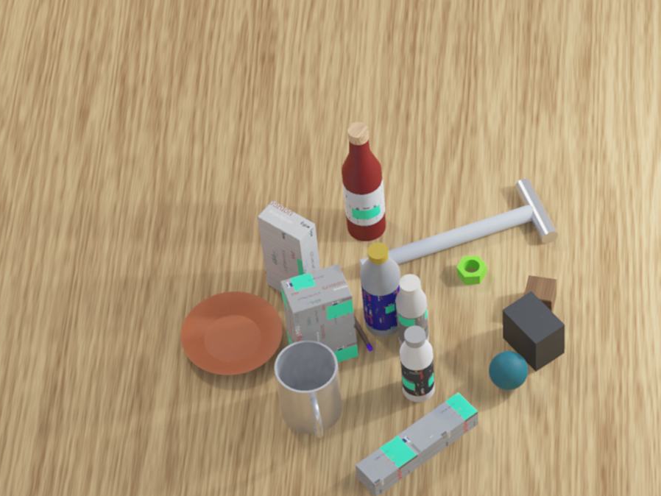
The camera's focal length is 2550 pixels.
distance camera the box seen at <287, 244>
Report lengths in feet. 12.2
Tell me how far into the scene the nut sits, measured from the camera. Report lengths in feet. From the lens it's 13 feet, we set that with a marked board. 13
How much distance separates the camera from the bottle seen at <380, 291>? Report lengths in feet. 12.5
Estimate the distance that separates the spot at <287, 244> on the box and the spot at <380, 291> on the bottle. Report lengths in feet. 0.5
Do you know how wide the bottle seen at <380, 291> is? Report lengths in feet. 0.2
